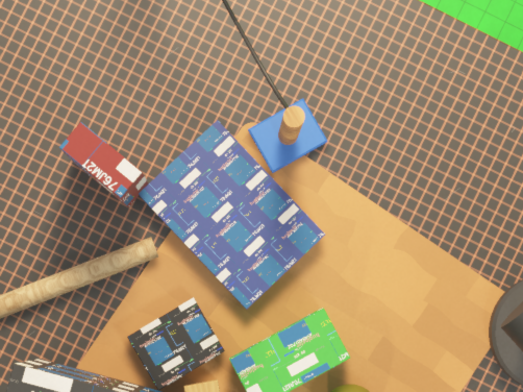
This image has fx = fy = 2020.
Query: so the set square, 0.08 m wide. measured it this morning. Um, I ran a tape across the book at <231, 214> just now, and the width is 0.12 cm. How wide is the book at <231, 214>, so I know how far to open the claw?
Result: Roughly 0.12 m. The 0.12 cm figure must have the wrong number or unit.
